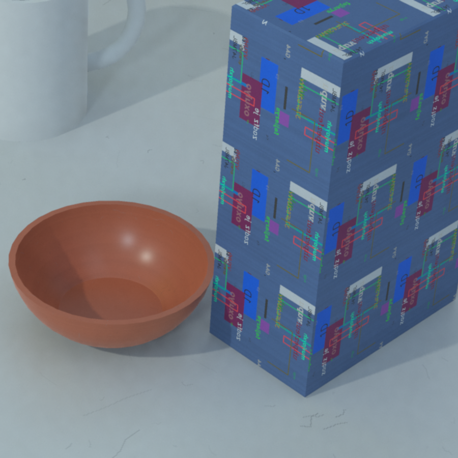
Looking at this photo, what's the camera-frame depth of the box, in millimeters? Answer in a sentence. The box sits 664 mm from the camera.
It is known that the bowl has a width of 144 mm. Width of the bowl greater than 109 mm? yes
